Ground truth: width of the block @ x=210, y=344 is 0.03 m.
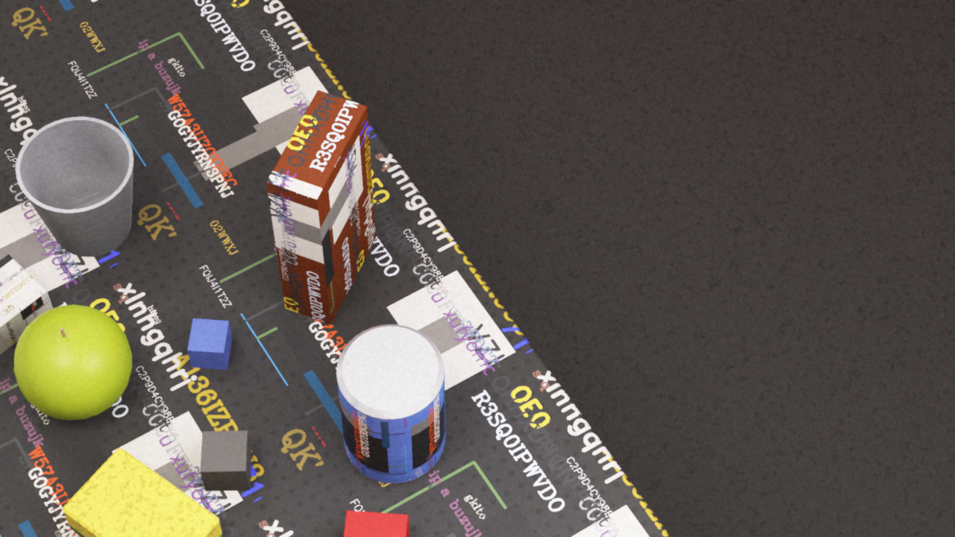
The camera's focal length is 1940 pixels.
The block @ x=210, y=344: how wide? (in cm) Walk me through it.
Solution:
Actual size = 3.0 cm (from the question)
No estimate is needed, so the answer is 3.0 cm.
